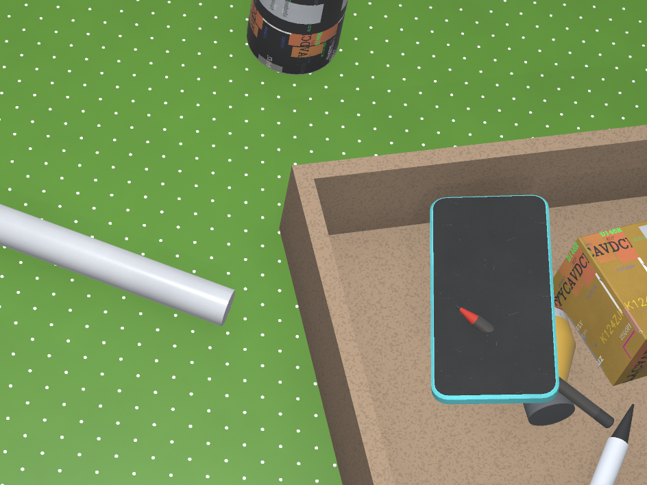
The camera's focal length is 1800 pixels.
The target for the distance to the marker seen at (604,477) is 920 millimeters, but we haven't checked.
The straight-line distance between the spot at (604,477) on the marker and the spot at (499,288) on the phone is 135 millimeters.
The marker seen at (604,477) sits 1121 millimeters from the camera.
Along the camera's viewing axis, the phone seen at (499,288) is 1119 millimeters out.
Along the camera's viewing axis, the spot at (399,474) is 1121 millimeters out.
